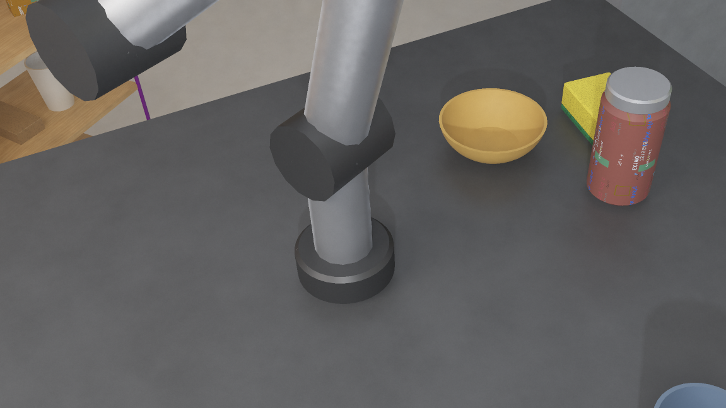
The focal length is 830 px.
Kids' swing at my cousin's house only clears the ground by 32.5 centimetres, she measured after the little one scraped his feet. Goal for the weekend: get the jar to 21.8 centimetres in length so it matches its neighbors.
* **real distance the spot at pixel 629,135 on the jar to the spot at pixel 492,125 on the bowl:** 19.3 centimetres.
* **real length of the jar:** 13.3 centimetres.
